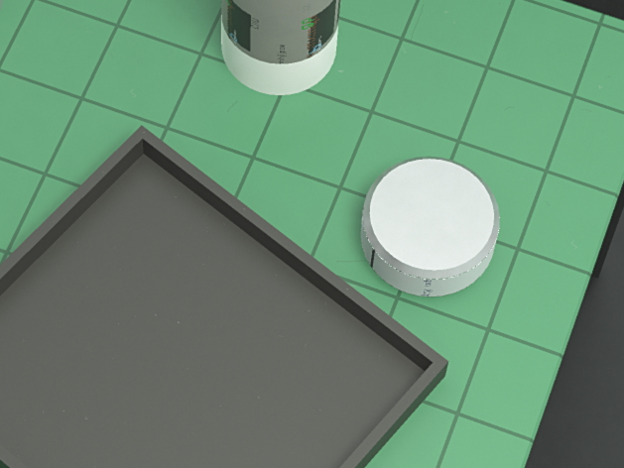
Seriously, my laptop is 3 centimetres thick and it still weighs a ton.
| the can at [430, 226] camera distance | 136 centimetres. |
